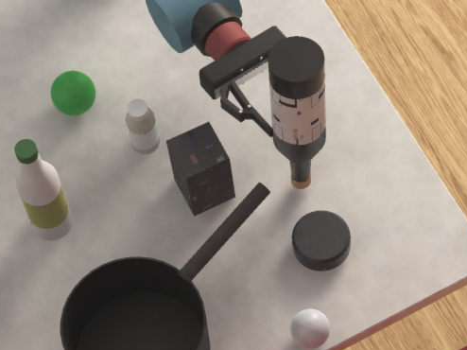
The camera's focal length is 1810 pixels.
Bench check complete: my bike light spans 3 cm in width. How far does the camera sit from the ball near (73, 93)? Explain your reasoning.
Real span ≈ 6.4 cm
Edge pixels: (57, 77), (88, 108)
Span in pixels = √((88 − 57)² + (108 − 77)²) = 44 px
Depth = focal length × real span ÷ span in pixels = 1810 × 6.4 ÷ 44 = 263.3 cm
